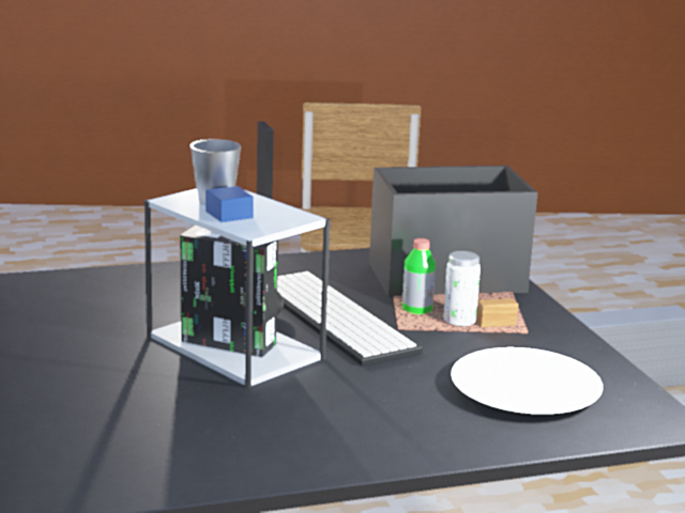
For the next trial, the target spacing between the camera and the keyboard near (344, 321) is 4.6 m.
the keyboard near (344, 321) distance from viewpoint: 2.4 m
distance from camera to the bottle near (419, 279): 2.4 m
